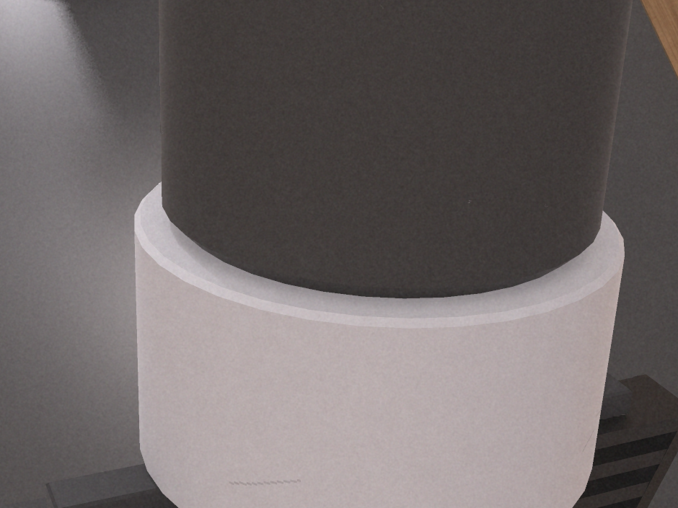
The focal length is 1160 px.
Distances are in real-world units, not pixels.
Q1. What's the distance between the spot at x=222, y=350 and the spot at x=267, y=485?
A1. about 0.9 inches

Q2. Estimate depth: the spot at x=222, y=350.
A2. about 6.8 inches

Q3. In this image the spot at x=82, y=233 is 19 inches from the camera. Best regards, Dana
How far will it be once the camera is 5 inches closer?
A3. 14 inches

